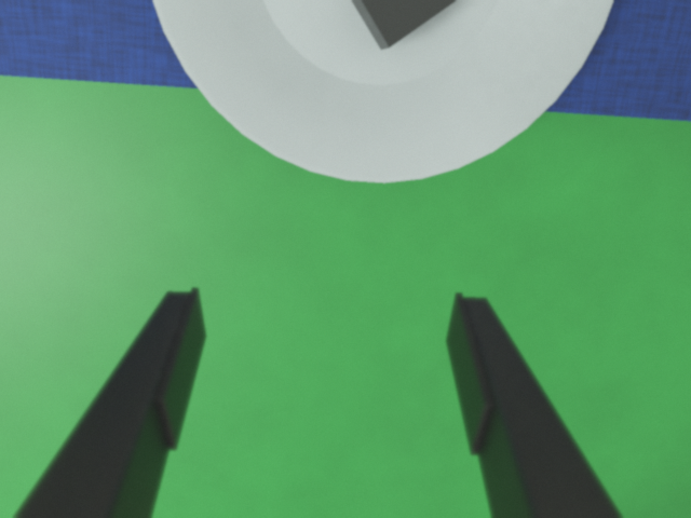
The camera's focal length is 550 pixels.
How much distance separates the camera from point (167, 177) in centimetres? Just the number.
28.9

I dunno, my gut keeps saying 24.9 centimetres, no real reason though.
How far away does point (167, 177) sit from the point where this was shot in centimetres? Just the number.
28.9

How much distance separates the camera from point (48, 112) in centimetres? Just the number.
27.5

